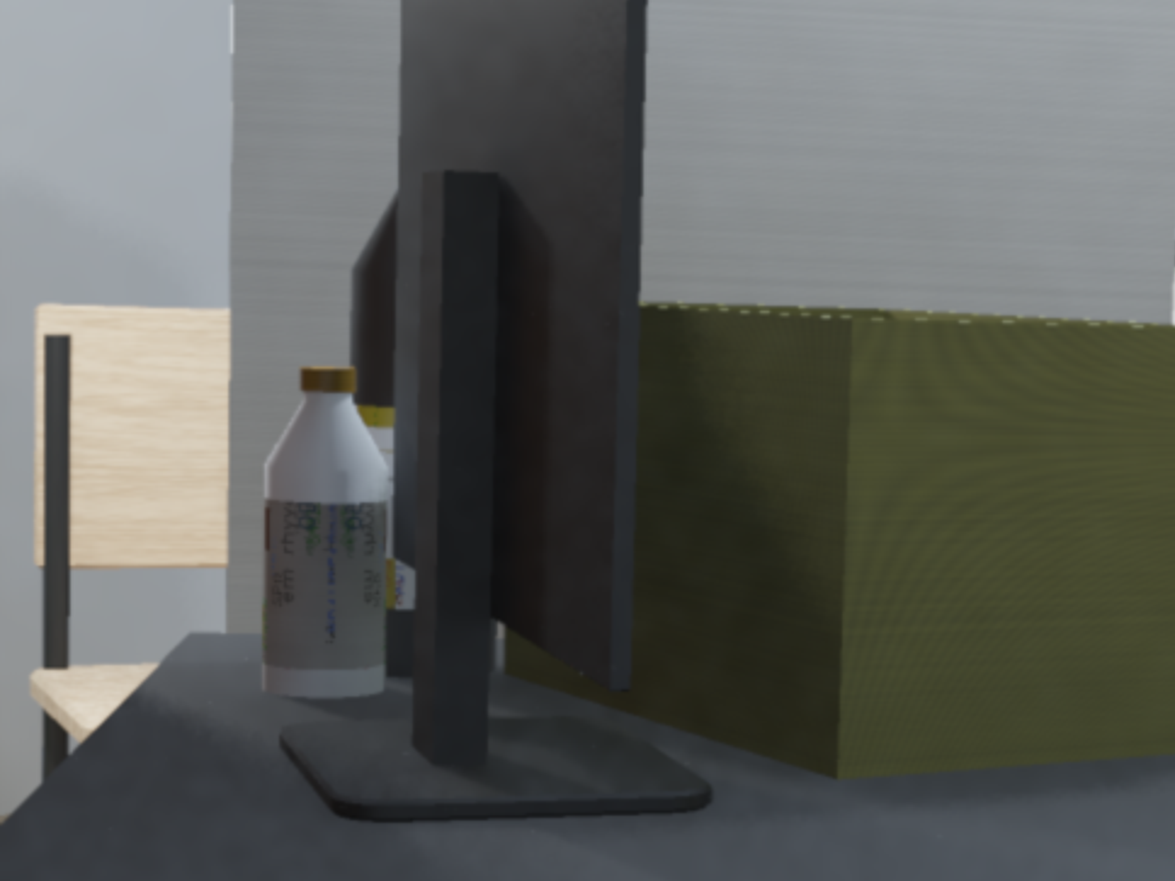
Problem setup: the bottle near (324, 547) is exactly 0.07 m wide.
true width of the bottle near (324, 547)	0.07 m
